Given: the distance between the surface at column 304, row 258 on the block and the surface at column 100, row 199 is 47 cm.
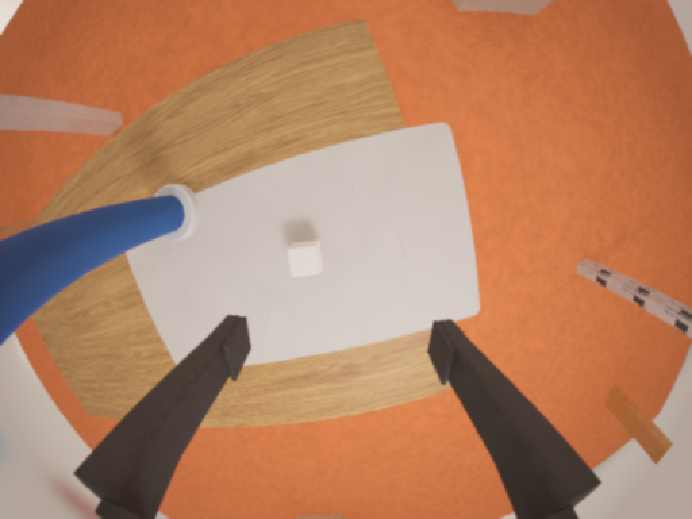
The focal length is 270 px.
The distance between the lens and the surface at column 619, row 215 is 110.9 cm.
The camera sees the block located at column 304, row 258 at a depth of 37.3 cm.
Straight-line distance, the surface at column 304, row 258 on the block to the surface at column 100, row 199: 47 cm.
